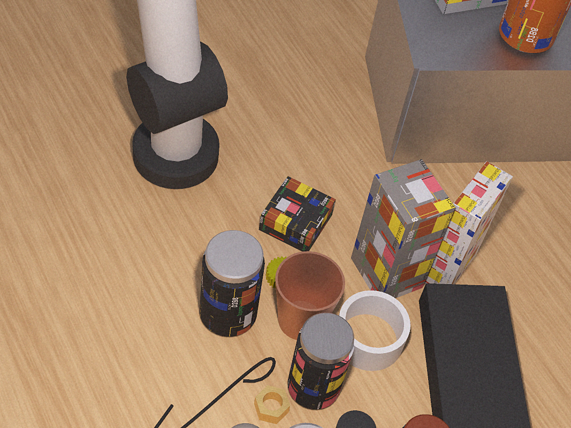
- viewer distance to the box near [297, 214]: 53.1 inches.
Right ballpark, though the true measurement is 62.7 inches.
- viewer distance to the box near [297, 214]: 62.7 inches.
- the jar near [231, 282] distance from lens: 54.1 inches.
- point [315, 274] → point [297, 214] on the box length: 5.3 inches.
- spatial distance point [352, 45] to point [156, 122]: 21.3 inches.
